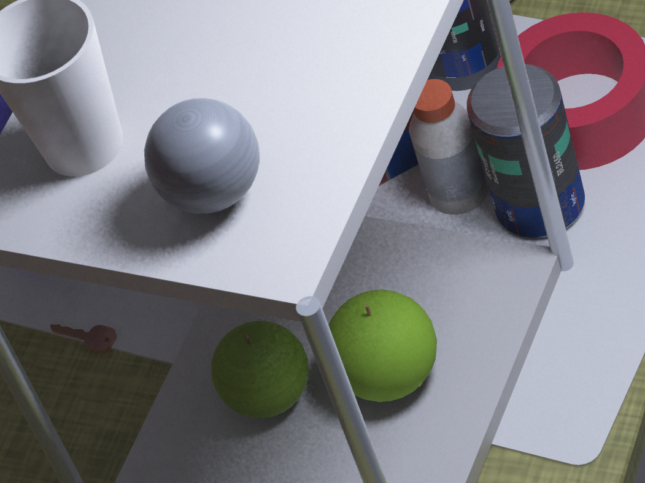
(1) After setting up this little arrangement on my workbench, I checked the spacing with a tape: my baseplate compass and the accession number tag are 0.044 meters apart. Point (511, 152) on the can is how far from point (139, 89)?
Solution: The Euclidean distance from point (511, 152) on the can to point (139, 89) measures 0.33 meters.
